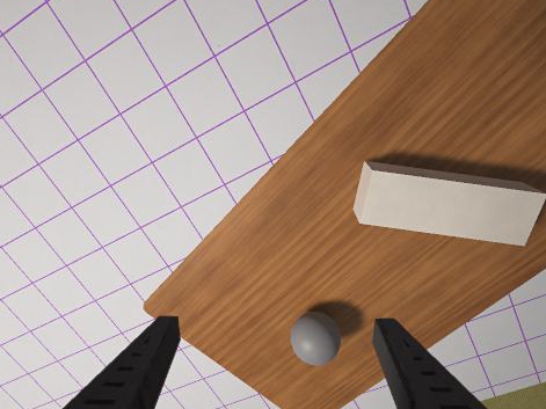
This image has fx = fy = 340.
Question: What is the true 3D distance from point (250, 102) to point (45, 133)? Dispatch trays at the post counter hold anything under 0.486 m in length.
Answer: 0.215 m

